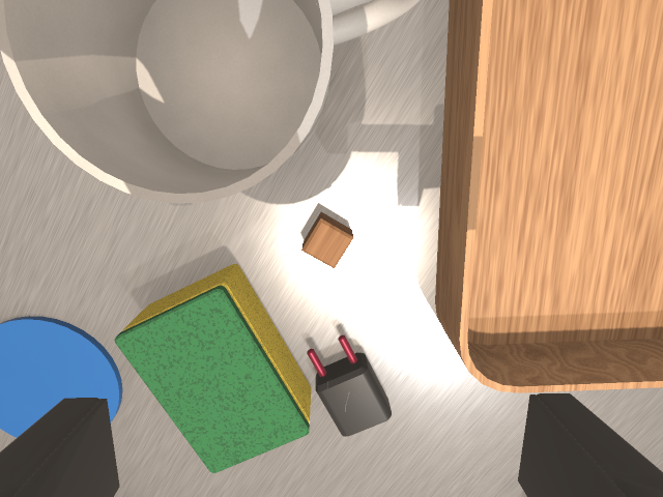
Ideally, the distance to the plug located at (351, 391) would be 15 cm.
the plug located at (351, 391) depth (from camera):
21 cm
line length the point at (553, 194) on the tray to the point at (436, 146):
7 cm
